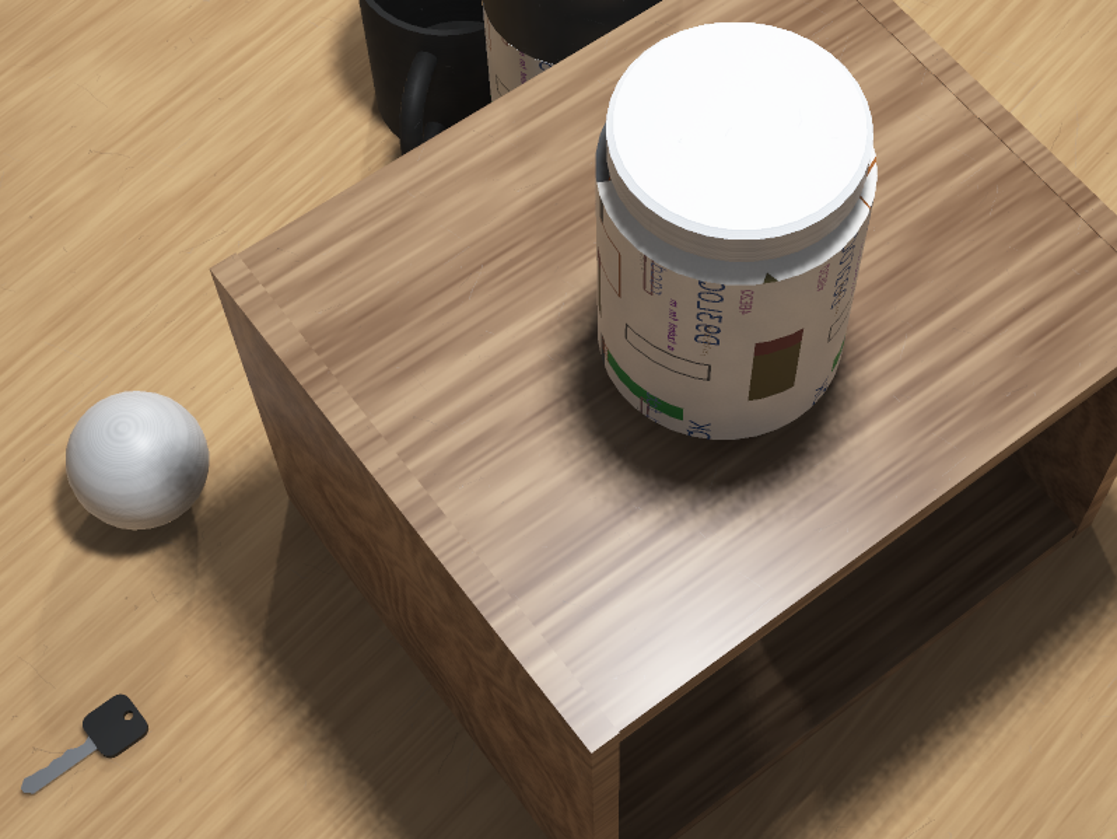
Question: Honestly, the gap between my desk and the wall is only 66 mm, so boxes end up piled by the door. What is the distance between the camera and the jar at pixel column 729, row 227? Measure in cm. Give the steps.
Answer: Physical size ≈ 7.8 cm
Edge pixels: (596, 231), (867, 231)
Apparent size = 867 - 596 = 271 px
Focal length ≈ 1940 px
Depth = focal length · physical size / apparent size = 1940 · 7.8 / 271 = 55.8 cm
